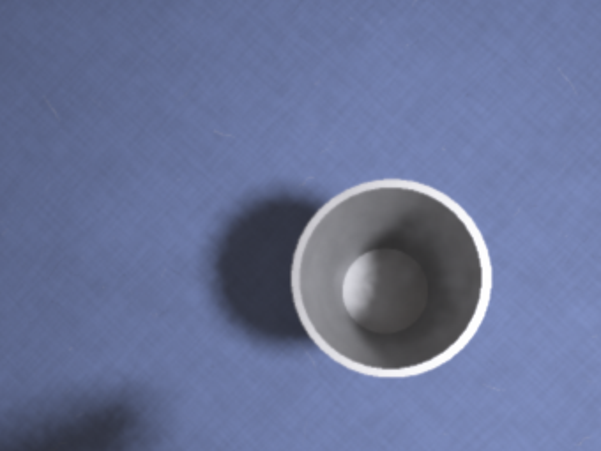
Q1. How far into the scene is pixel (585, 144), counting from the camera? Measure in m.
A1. about 0.345 meters

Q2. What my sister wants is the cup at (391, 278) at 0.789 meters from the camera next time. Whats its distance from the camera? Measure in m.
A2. about 0.343 meters

